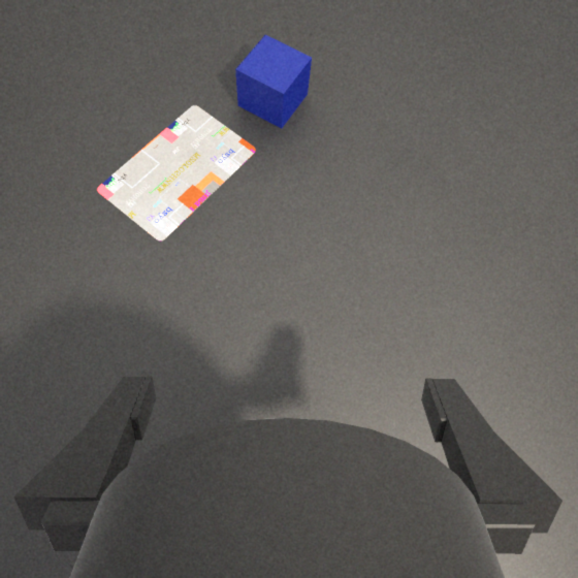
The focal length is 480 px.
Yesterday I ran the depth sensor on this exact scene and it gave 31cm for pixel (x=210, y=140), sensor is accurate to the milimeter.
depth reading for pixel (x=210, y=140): 31cm
